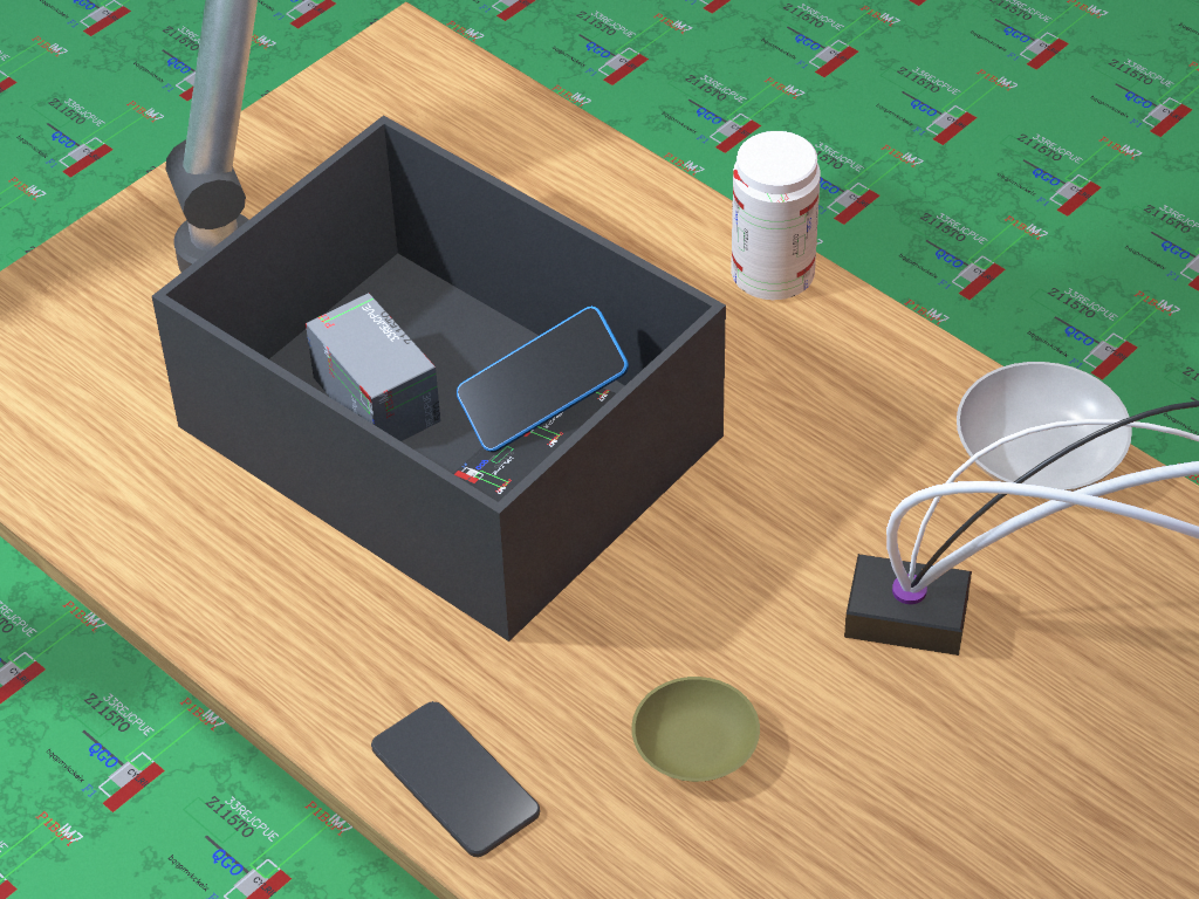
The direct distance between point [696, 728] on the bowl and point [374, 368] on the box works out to 0.45 m.
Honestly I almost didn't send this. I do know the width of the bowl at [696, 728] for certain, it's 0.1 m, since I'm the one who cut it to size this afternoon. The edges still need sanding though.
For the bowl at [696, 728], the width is 0.1 m.
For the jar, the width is 0.07 m.
